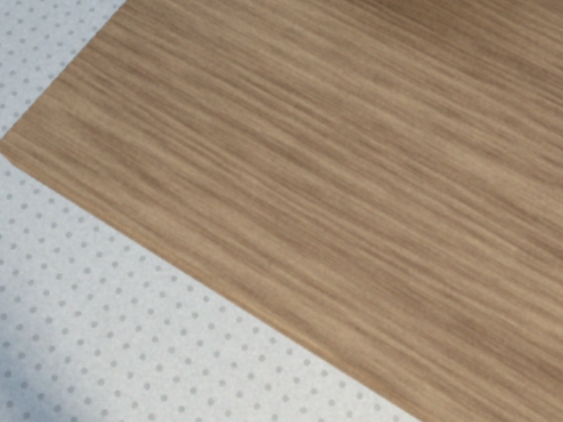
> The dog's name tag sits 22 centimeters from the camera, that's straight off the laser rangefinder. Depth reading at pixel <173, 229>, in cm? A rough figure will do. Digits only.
29
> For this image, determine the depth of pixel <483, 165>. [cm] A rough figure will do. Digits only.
31
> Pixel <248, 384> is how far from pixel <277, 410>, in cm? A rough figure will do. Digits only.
8
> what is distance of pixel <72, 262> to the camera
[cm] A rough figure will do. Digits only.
115
